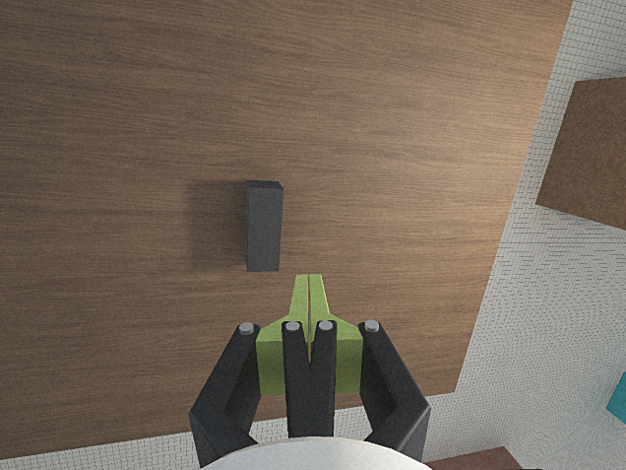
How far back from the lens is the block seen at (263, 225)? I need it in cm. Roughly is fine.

about 39 cm

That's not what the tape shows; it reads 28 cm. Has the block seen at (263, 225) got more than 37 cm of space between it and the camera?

no

